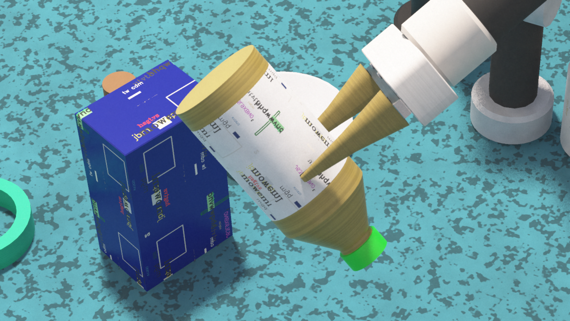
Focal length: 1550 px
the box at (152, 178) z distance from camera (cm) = 127.5
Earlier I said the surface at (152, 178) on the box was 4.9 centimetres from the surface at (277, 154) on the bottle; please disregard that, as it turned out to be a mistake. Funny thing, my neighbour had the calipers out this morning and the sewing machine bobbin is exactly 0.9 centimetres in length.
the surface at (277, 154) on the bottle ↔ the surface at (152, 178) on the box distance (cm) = 31.2
